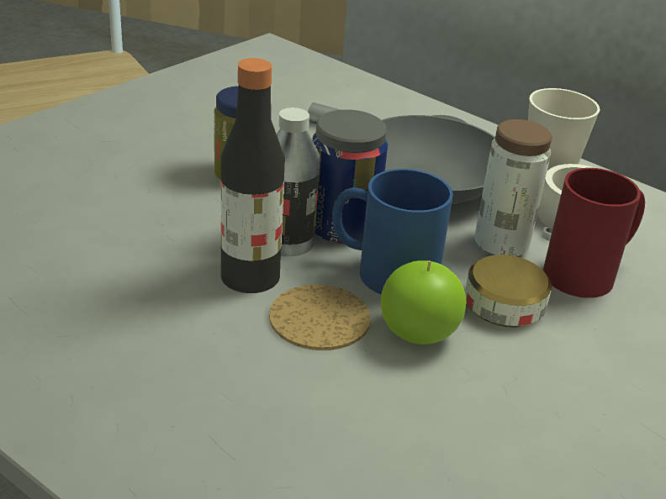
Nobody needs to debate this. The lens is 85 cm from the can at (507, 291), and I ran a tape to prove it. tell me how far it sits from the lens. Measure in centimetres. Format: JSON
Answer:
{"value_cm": 85}
